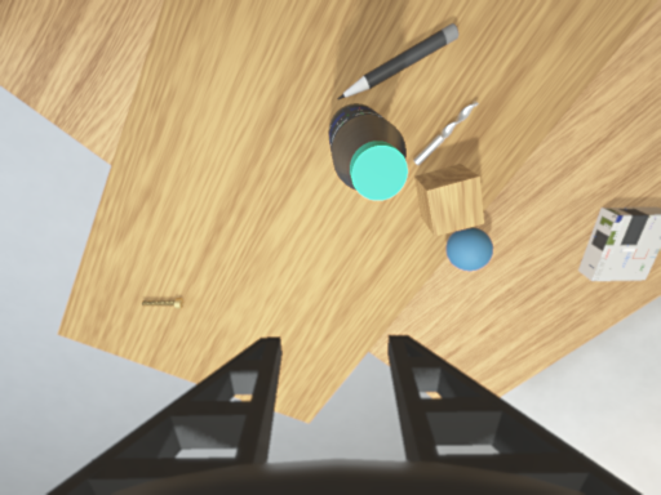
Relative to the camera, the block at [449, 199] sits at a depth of 29.5cm.
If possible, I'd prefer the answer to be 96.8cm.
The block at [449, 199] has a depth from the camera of 29.5cm.
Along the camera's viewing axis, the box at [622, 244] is 34.6cm out.
